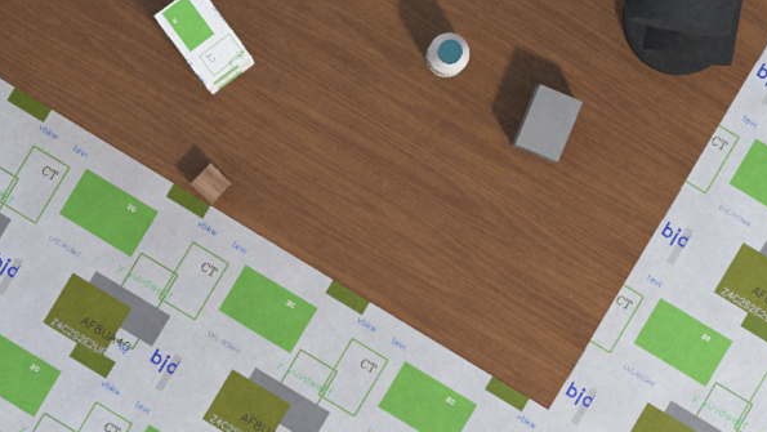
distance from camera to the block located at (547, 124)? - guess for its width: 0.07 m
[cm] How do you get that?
Physical size ≈ 5.7 cm
Edge pixels: (525, 114), (568, 132)
Size in the image = √((568 - 525)² + (132 - 114)²) = 47 px
Focal length ≈ 2700 px
Distance from the camera = focal length · physical size / size in the image = 2700 · 5.7 / 47 = 327.4 cm
